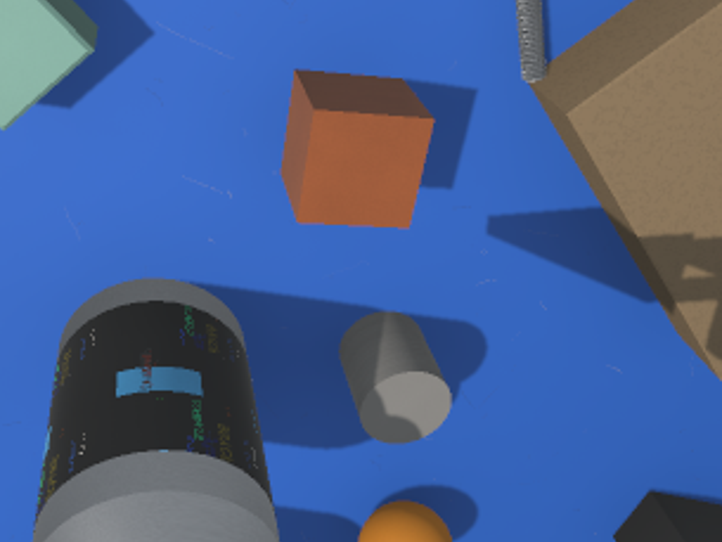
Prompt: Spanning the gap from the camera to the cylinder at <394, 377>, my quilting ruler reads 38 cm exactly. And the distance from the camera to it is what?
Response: 38 cm.

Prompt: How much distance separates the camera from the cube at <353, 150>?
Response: ~31.9 cm.

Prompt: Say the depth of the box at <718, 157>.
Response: ~36.3 cm.

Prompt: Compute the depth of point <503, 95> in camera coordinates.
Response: ~37.4 cm.

